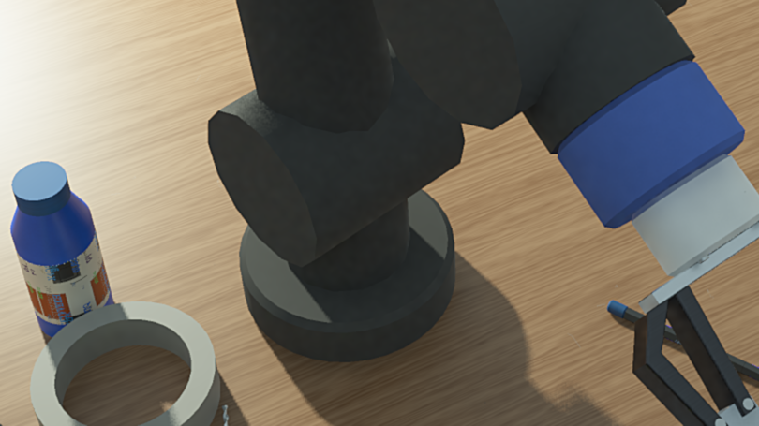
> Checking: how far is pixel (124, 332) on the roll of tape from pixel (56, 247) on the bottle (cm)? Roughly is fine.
7 cm
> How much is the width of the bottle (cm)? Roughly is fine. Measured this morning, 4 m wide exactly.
That 4 m doesn't fit this picture. I'd estimate 4 cm.
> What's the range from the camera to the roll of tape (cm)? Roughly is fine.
94 cm
